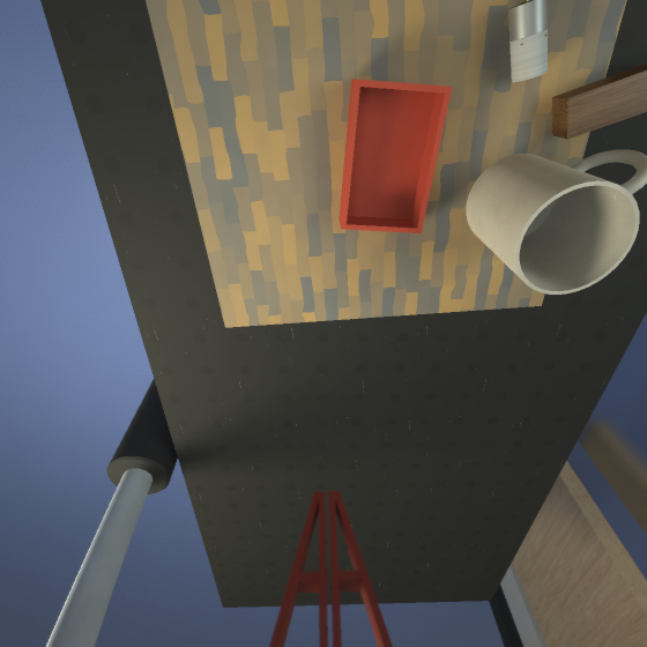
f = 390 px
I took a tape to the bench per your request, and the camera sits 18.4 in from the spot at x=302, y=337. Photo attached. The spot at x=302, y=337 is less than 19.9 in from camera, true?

yes

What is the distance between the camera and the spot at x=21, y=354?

approximately 53.4 in

